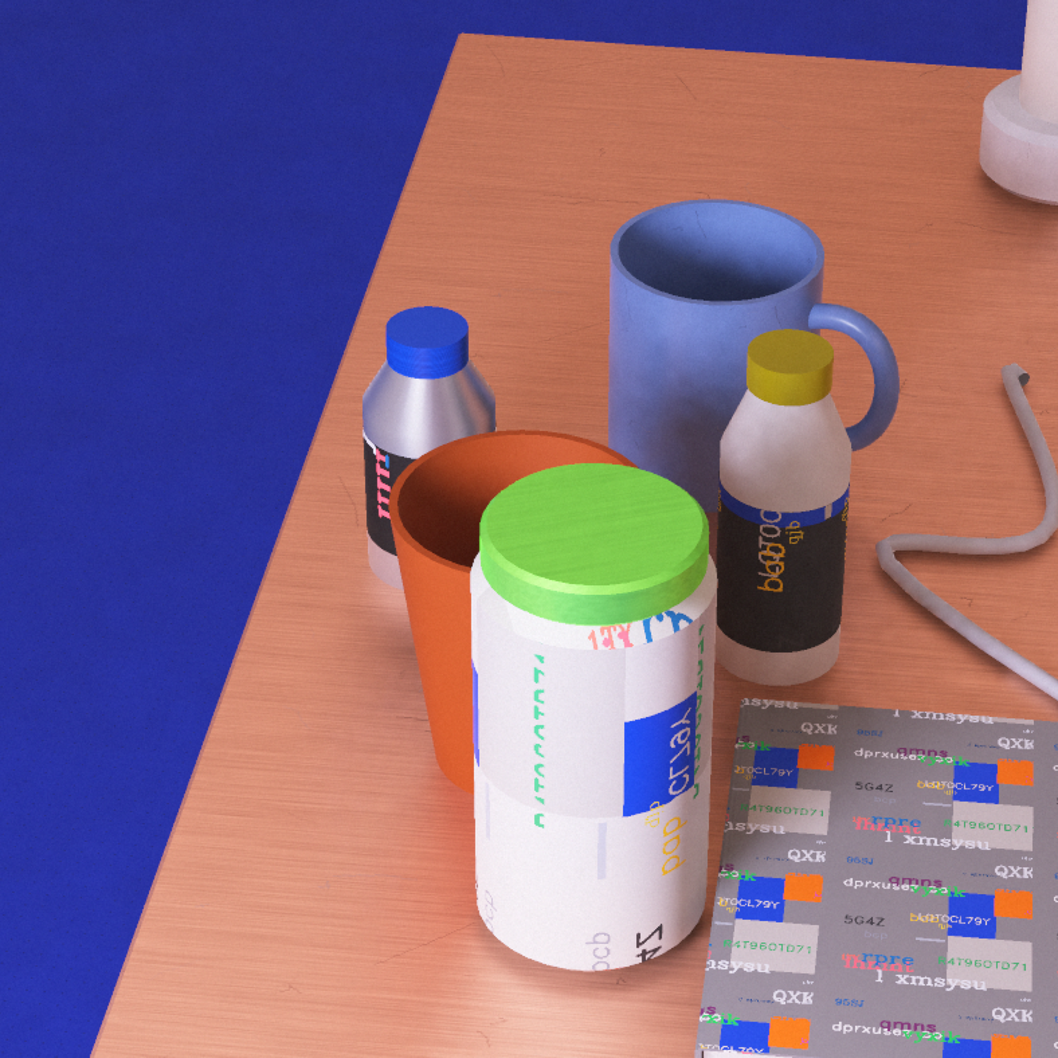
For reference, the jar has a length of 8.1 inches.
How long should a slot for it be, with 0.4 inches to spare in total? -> 8.5 inches.
